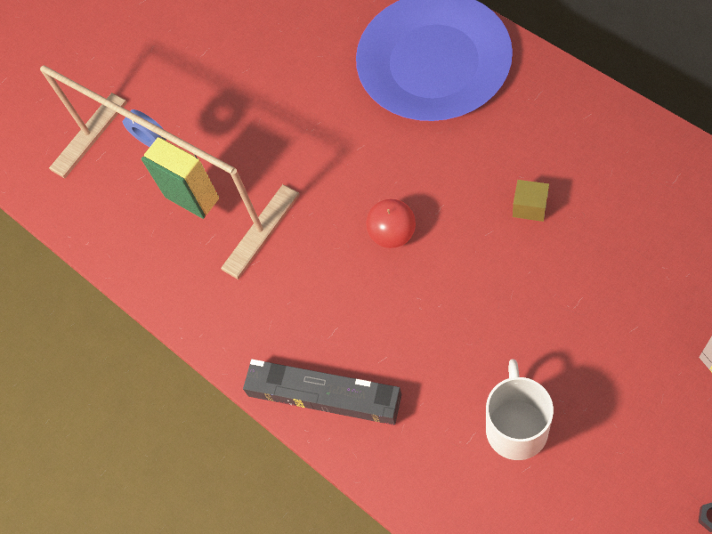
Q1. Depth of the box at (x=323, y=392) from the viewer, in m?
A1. approx. 1.32 metres

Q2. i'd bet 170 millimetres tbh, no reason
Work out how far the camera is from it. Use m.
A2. approx. 1.32 metres

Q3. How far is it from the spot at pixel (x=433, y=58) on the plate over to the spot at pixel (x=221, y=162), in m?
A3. approx. 0.44 metres

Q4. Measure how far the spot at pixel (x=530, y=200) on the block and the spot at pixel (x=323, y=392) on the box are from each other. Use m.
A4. approx. 0.4 metres

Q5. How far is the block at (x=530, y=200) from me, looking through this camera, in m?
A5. approx. 1.39 metres

